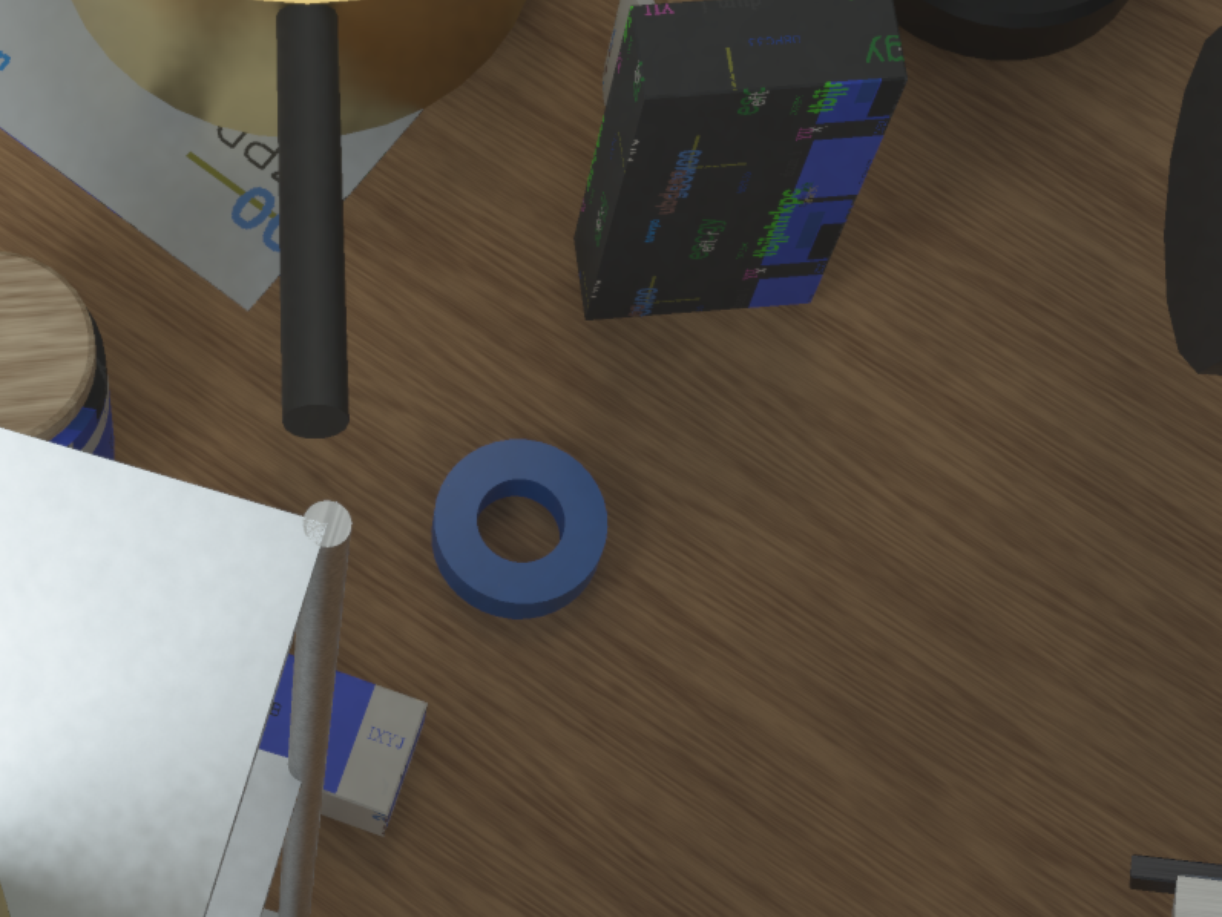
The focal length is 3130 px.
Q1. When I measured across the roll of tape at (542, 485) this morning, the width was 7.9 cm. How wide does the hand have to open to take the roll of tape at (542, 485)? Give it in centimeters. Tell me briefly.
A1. Based on your figure, 7.9 cm.

